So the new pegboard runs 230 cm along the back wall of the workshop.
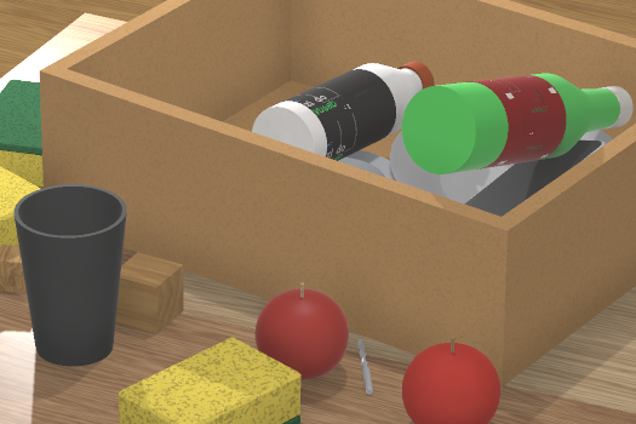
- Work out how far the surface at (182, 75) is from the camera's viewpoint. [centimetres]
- 263 cm
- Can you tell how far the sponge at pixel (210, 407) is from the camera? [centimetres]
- 226 cm
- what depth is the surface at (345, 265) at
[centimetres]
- 240 cm
